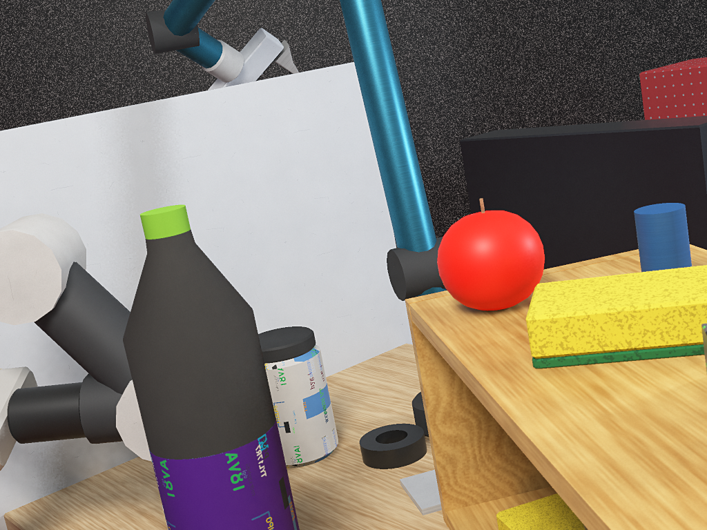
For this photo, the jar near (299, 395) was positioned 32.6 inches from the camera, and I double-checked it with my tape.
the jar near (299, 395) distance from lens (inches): 32.6
